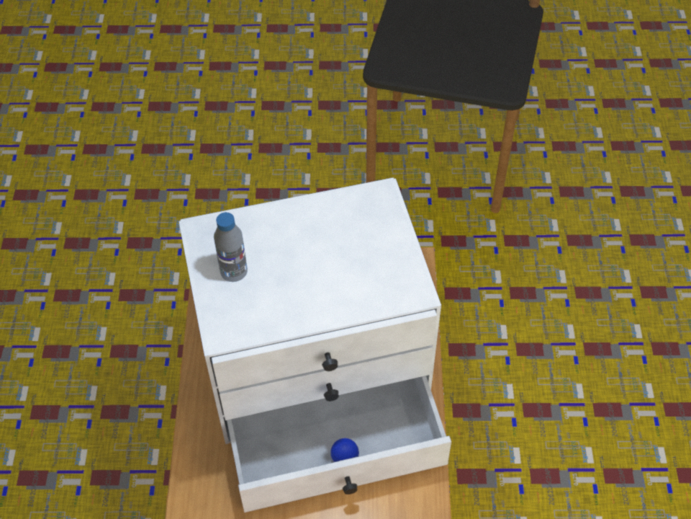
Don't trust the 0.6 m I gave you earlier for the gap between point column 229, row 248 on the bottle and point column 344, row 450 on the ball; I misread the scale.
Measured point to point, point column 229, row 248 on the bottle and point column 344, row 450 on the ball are 0.45 m apart.
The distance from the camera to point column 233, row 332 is 1.71 m.
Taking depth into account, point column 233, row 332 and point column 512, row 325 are 1.28 m apart.
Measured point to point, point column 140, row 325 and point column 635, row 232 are 1.44 m apart.
